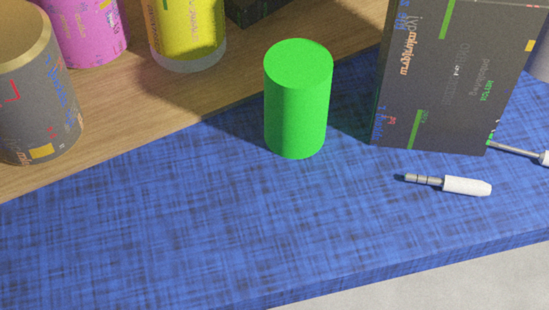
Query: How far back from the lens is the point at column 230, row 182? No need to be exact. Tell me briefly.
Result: Depth: 52 cm.
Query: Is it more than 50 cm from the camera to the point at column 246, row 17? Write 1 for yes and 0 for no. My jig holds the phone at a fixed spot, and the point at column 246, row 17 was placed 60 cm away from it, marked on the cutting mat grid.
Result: 1.
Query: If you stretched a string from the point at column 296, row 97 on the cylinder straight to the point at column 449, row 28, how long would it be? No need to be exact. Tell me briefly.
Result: 11 cm
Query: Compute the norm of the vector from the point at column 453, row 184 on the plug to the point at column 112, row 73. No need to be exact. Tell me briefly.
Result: Straight line: 30 cm.
